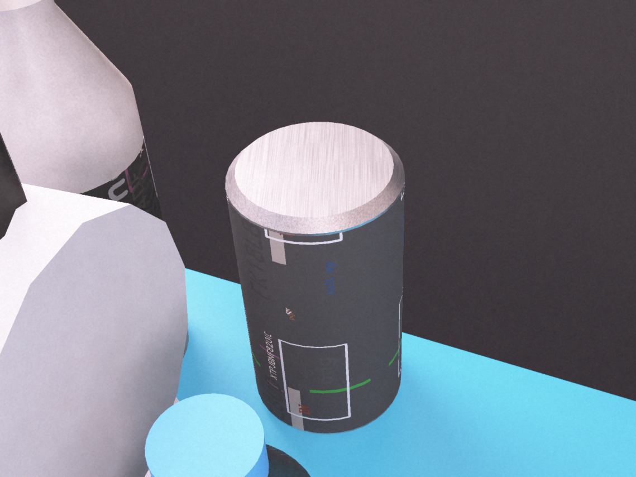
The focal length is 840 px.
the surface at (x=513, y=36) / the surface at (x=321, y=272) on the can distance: 43.3 centimetres
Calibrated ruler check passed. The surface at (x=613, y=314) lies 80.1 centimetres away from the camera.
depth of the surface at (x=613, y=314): 80.1 centimetres
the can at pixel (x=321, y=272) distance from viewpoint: 29.8 centimetres
